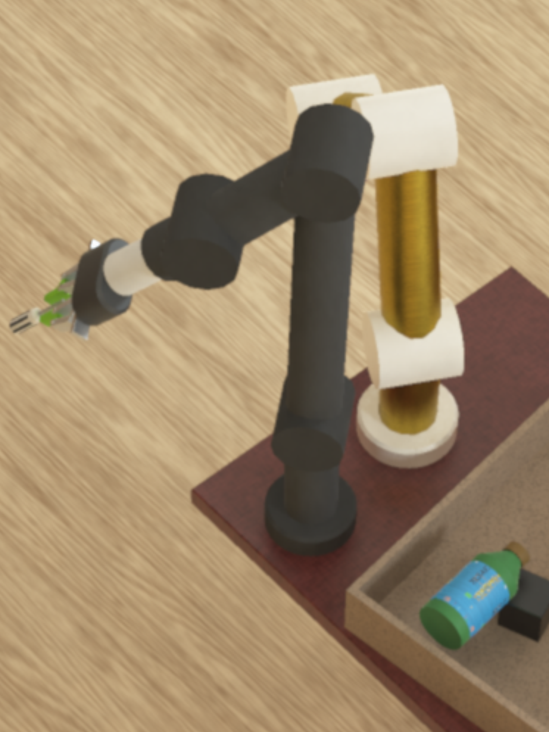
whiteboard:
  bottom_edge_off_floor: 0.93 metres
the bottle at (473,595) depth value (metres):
3.54
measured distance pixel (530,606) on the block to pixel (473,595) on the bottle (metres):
0.09
